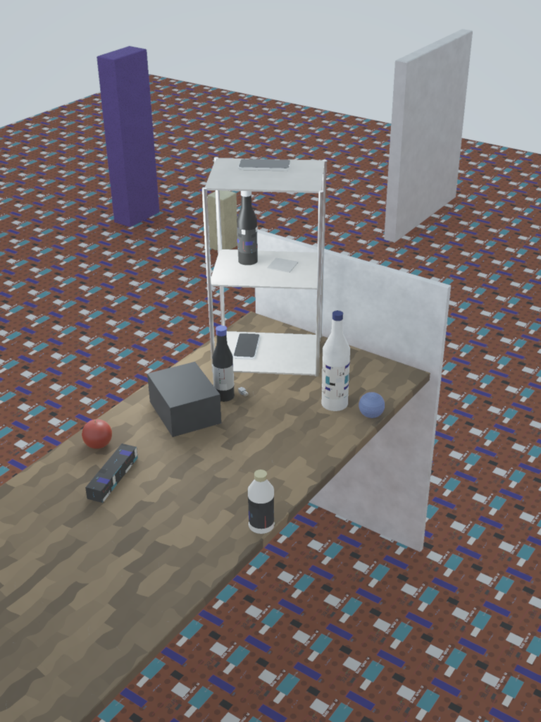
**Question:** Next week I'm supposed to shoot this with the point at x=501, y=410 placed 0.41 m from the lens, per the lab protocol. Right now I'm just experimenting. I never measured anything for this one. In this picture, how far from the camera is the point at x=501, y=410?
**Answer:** 4.01 m.

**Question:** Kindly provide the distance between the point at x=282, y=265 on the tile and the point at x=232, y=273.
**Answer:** 0.16 m.

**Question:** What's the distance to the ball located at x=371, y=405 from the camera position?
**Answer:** 2.62 m.

